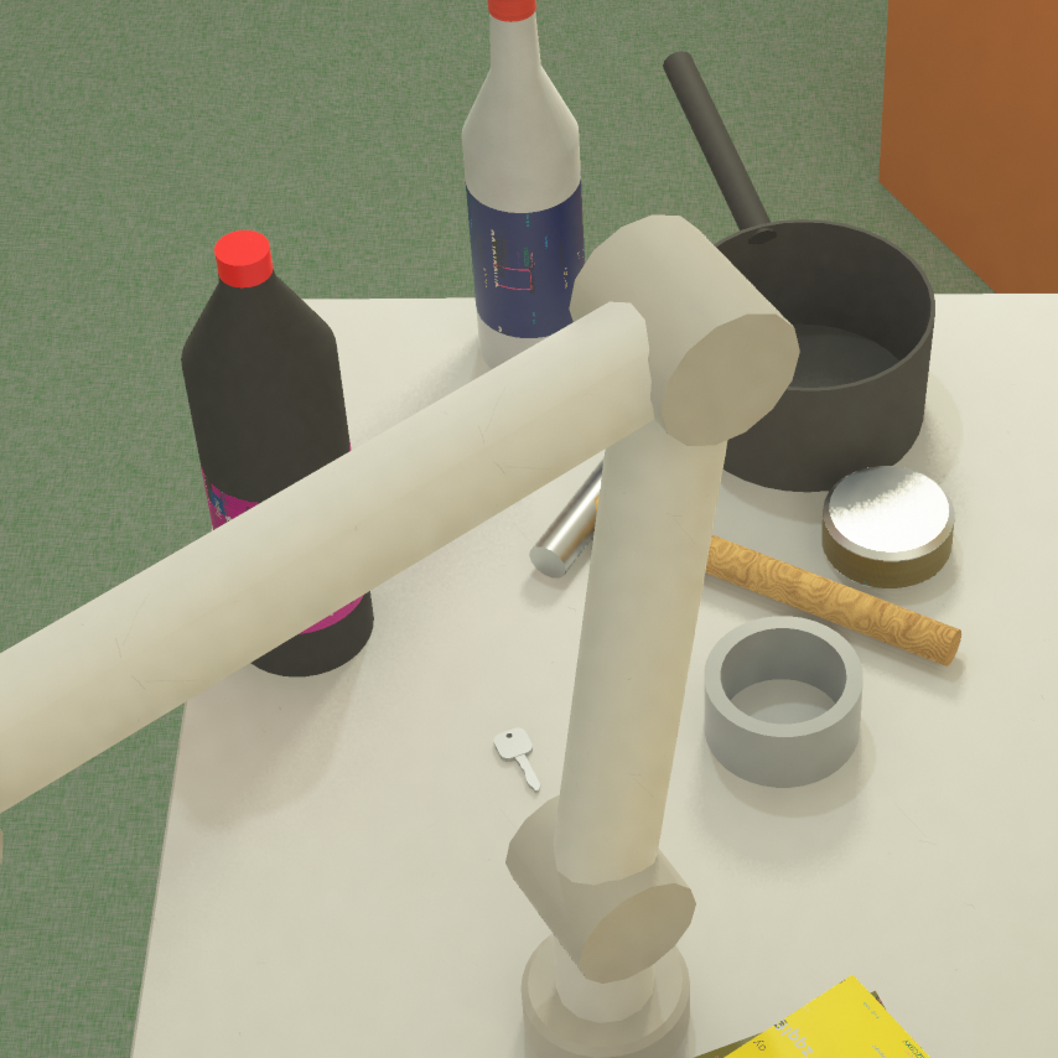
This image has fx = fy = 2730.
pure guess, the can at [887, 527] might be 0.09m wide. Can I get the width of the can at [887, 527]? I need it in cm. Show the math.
Depth ≈ 174.6 cm
Edges: (823, 524), (953, 531)
Apparent size = √((953 - 823)² + (531 - 524)²) = 130 px
Physical size = depth · apparent size / focal length = 174.6 · 130 / 2730 = 8.3 cm
